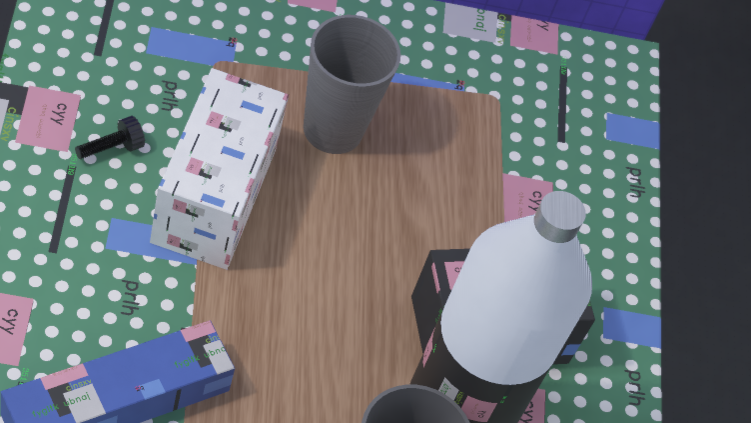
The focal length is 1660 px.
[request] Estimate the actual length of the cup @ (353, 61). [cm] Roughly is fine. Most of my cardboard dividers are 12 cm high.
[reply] 12
